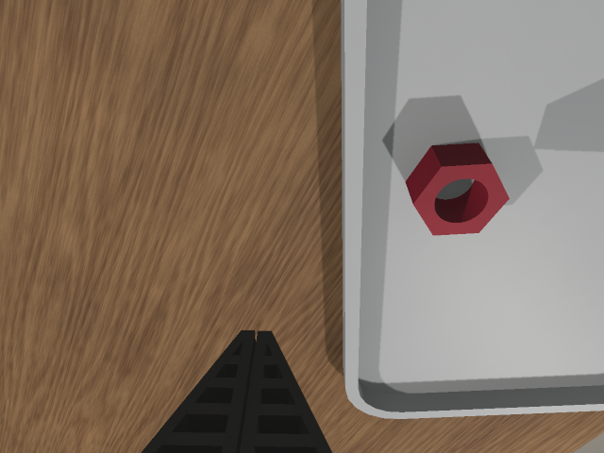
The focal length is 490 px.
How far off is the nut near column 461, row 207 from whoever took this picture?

Depth: 20.1 cm.

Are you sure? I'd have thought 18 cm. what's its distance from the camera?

Close to 20.1 cm.

